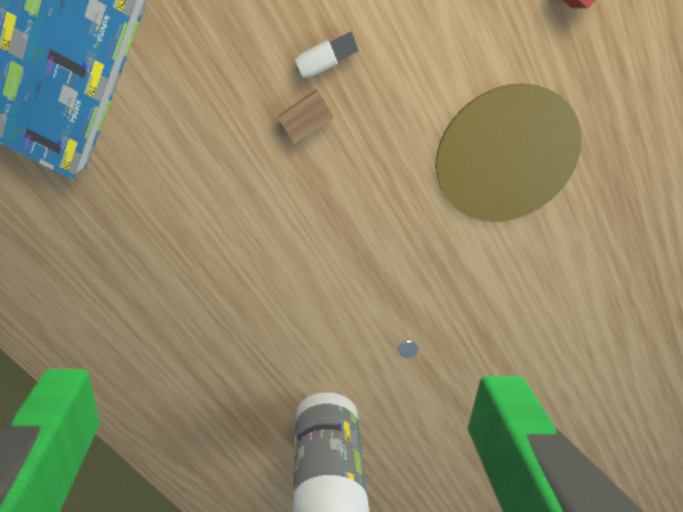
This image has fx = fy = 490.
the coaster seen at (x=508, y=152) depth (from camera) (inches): 15
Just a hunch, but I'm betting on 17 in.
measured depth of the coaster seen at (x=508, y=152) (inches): 15
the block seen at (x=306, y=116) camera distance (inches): 13
